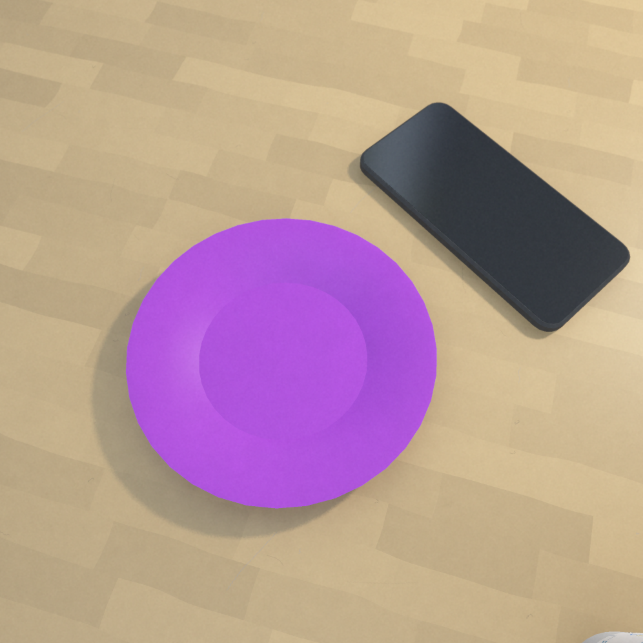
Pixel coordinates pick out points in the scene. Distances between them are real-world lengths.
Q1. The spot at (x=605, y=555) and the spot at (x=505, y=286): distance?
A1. approximately 14 centimeters

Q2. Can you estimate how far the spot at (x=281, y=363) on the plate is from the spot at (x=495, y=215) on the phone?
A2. approximately 15 centimeters

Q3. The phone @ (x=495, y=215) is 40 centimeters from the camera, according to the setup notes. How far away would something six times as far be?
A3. 240 centimeters

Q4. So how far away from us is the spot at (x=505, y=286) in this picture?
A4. approximately 38 centimeters

